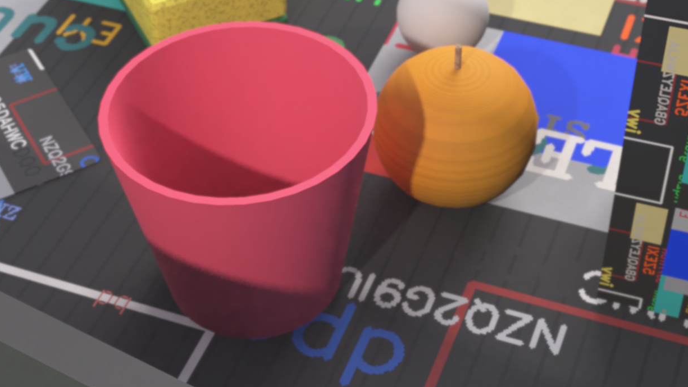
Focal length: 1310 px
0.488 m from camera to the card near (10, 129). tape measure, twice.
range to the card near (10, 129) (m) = 0.488
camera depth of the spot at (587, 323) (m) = 0.416
